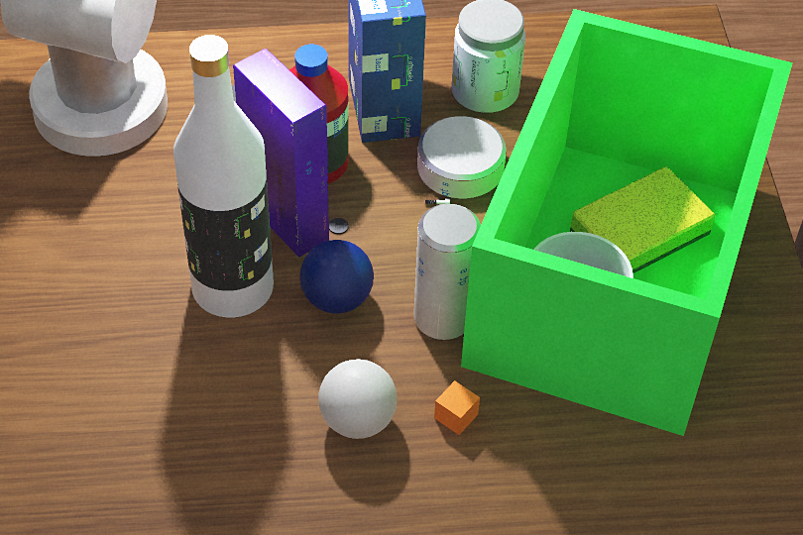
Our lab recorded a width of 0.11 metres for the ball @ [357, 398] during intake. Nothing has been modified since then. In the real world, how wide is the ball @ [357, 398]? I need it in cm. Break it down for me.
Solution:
Real span = 11.0 cm (your figure)
There's nothing to calculate: the width is 11.0 cm.
